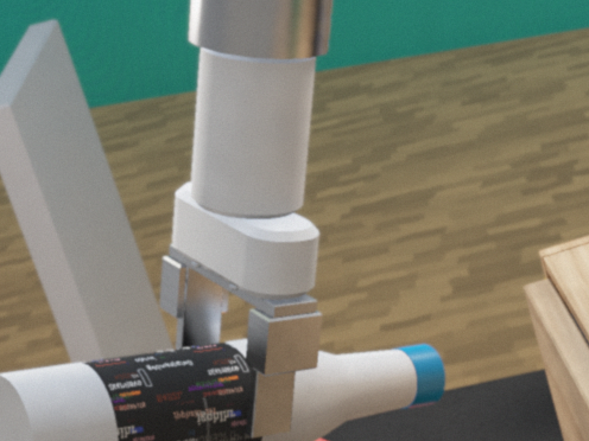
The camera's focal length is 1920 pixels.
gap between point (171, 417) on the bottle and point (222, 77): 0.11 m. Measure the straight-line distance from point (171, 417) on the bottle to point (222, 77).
0.11 m
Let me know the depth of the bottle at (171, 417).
0.614 m
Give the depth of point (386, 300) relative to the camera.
2.599 m
